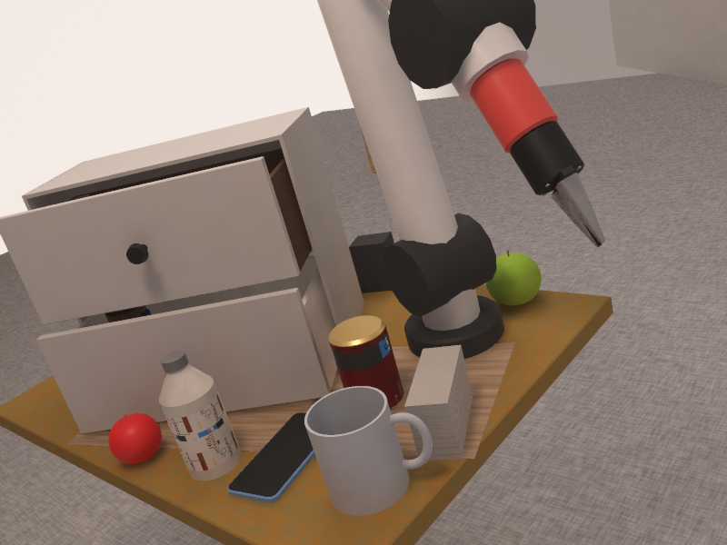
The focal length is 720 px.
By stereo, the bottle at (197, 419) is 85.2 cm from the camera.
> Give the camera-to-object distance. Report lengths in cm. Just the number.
85.2
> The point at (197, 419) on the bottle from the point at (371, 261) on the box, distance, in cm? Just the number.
48.9
